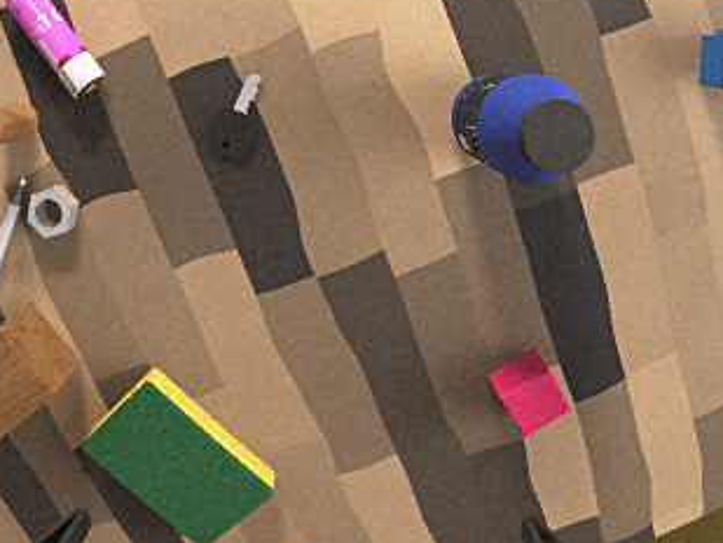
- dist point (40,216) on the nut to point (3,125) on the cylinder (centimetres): 6.8
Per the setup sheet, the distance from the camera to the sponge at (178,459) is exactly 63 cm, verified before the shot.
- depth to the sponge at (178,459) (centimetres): 63
